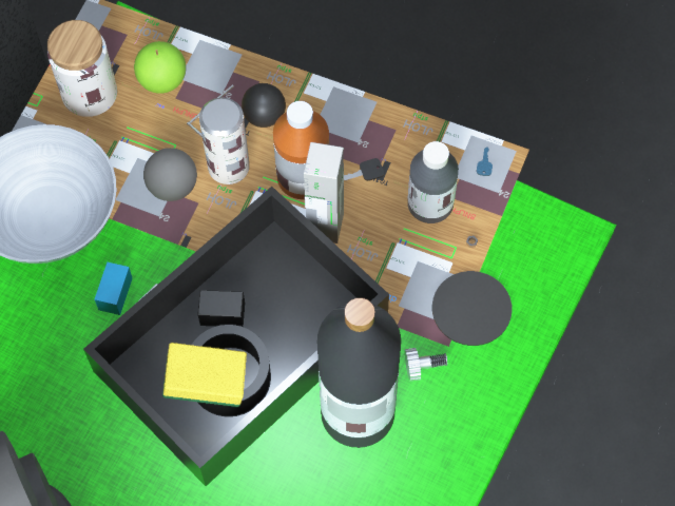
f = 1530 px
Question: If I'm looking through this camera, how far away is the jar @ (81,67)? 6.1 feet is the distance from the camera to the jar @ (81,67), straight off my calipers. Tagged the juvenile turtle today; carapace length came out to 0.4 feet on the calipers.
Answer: 6.1 feet.

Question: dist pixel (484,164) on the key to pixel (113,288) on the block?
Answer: Roughly 1.6 feet.

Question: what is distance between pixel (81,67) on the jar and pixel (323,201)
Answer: Roughly 1.1 feet.

